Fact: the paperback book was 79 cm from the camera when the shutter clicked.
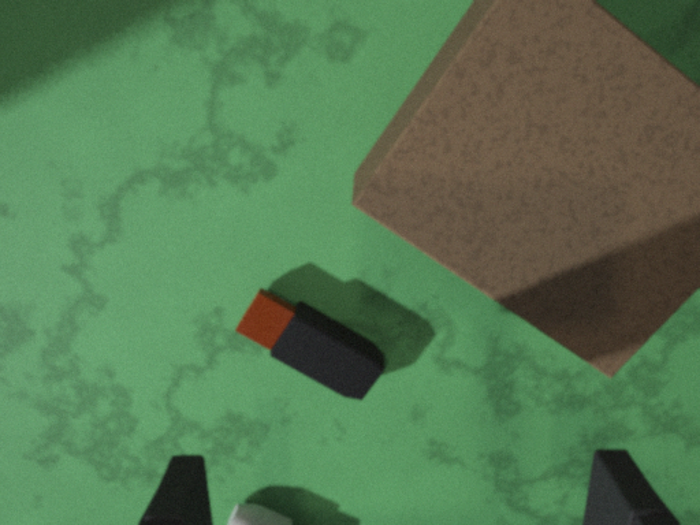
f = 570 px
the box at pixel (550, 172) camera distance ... 13.6 cm.
